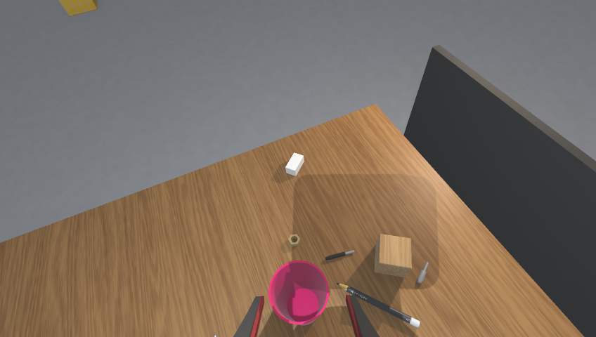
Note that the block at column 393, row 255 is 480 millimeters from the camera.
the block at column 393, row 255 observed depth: 480 millimeters
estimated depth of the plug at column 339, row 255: 532 millimeters
